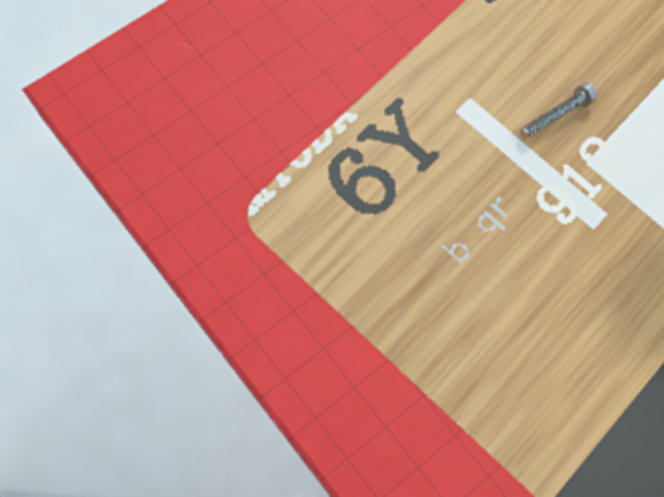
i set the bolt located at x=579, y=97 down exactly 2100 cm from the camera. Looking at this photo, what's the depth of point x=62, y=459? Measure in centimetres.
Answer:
Point x=62, y=459 sits about 80 cm away.
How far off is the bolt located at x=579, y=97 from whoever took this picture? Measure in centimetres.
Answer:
Roughly 27.1 cm. The 2100 cm figure must have the wrong number or unit.
